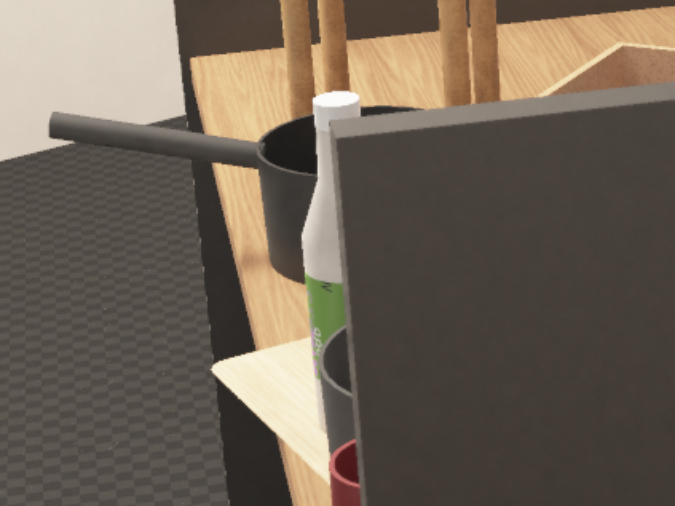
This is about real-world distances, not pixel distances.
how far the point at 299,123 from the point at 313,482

1.5 feet.

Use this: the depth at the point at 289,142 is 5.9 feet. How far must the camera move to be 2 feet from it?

3.9 feet.

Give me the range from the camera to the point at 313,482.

4.6 feet.

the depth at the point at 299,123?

5.9 feet.

